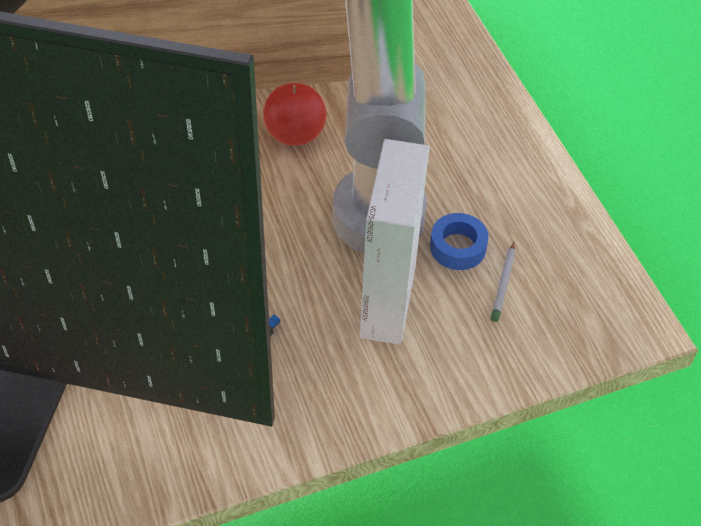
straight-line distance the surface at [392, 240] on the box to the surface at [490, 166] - 0.278 m
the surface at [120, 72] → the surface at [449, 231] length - 0.528 m
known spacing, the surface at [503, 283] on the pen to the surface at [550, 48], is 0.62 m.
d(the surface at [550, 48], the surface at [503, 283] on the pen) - 0.62 m
